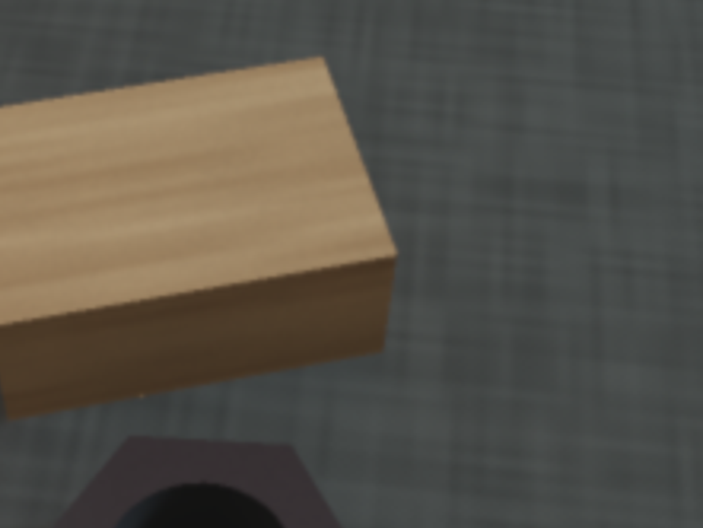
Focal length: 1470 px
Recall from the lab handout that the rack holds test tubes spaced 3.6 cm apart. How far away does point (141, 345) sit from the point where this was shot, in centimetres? 14.4 cm.
